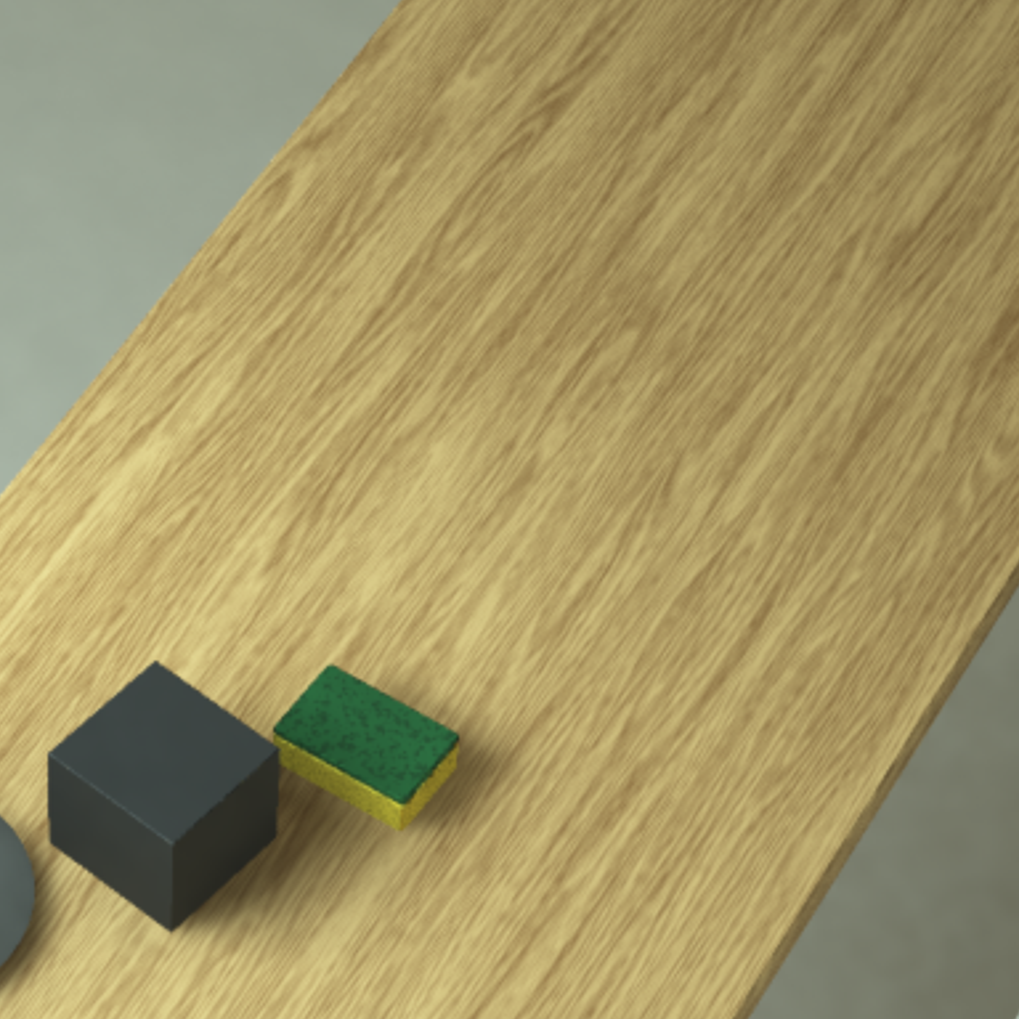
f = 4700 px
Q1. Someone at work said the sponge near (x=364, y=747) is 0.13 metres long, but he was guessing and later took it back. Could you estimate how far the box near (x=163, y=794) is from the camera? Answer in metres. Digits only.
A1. 2.56

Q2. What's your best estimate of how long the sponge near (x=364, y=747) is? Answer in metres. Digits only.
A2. 0.1

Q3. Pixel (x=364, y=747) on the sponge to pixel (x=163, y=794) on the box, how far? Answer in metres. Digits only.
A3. 0.15

